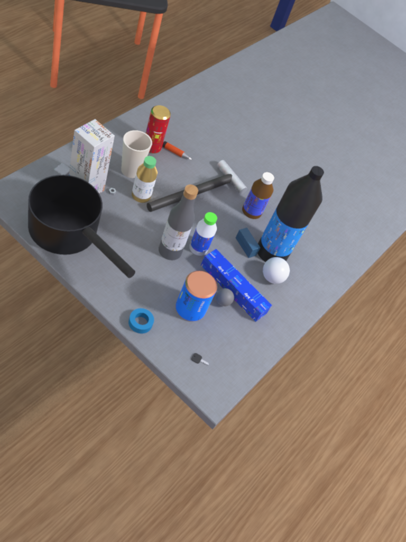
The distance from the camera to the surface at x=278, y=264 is 1.6 m.
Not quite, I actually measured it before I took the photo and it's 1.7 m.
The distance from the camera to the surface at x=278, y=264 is 1.7 m.
